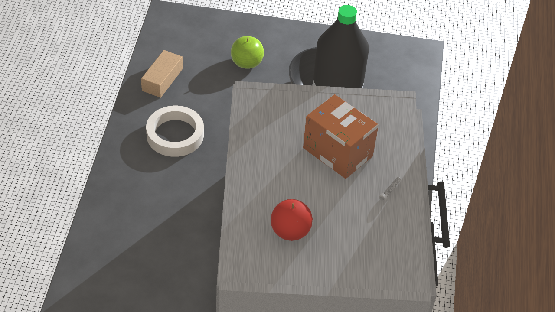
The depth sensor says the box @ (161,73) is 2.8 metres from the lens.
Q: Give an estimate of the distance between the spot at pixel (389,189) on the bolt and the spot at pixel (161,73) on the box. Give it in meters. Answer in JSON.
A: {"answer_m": 0.84}
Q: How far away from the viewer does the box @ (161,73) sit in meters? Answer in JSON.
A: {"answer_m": 2.8}
